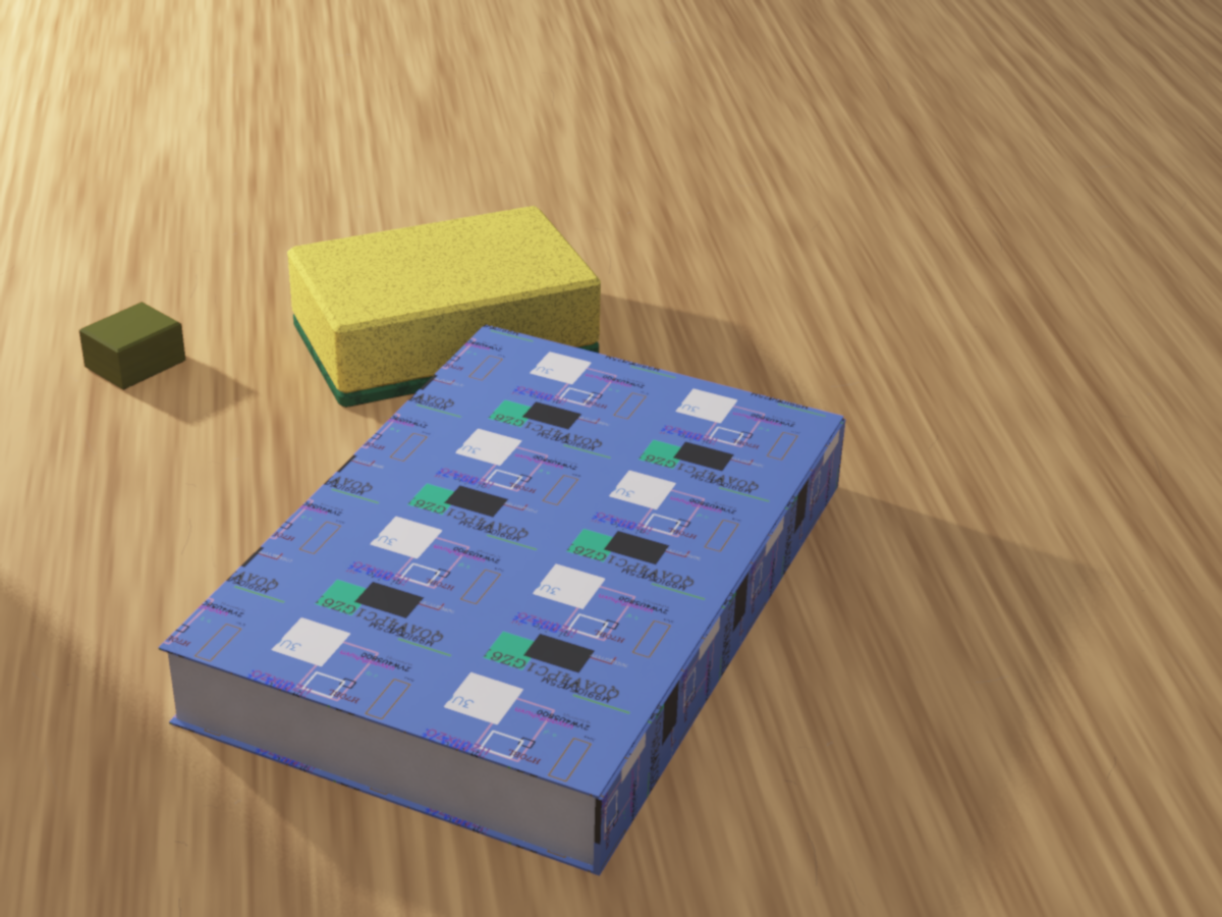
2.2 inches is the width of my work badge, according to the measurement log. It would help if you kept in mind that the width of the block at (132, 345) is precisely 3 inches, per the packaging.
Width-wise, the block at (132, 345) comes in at 3 inches.
